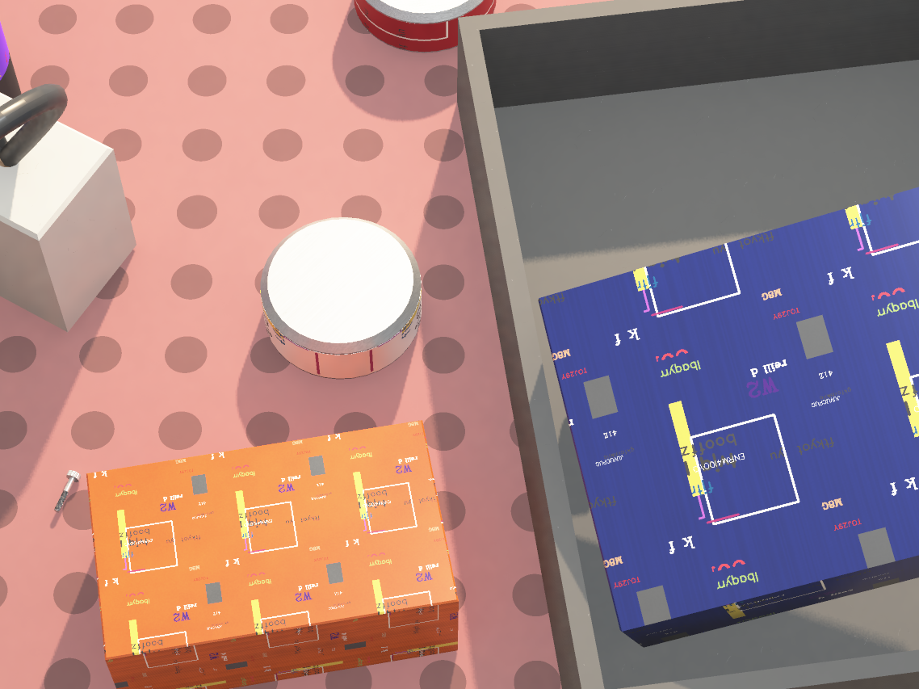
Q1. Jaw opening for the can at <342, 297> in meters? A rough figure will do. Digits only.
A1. 0.08

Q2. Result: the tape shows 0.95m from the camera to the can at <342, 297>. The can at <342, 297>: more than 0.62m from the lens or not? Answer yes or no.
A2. Yes

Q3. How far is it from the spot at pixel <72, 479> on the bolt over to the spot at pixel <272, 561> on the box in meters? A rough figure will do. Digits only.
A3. 0.13

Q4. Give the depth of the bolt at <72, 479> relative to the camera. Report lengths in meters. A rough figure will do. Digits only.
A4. 0.93

